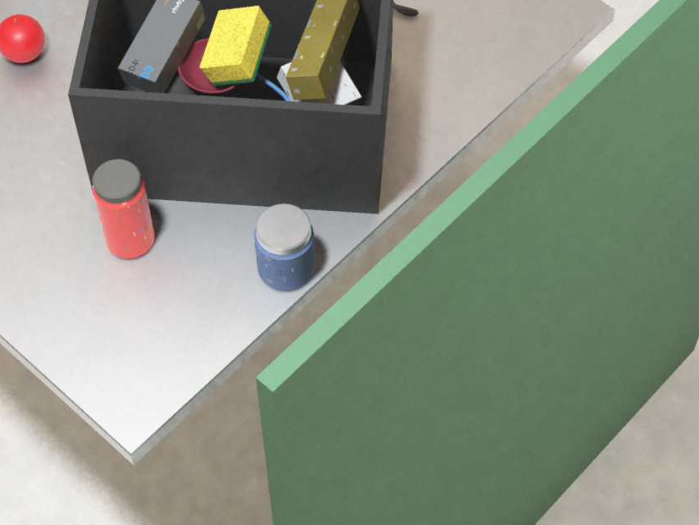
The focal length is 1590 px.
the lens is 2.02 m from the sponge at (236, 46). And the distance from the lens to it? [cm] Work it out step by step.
Depth ≈ 202.0 cm (from the question)
There's nothing to calculate: the depth is 202.0 cm.
